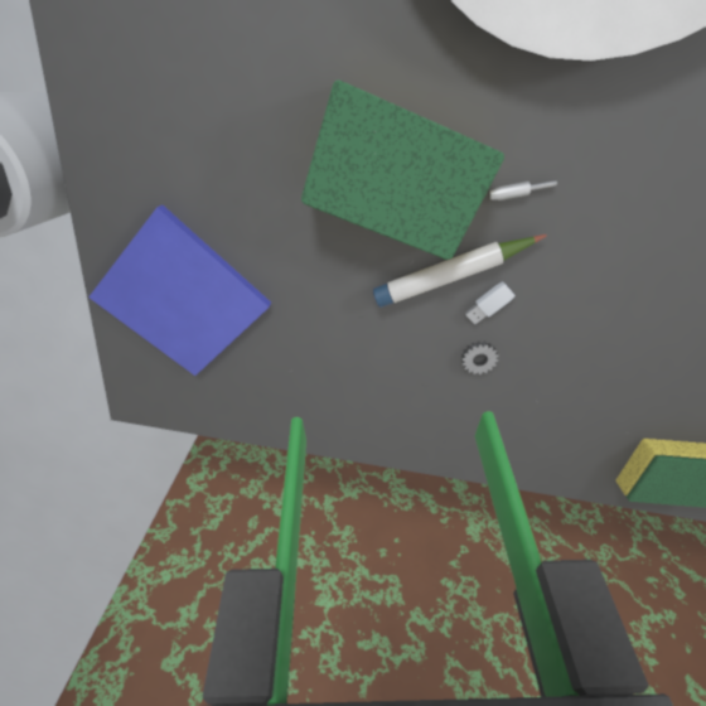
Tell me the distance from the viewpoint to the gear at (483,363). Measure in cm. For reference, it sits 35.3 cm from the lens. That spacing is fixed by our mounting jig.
35.3 cm, as you mentioned.
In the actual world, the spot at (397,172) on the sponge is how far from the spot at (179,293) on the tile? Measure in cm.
It comes to 20.1 cm.
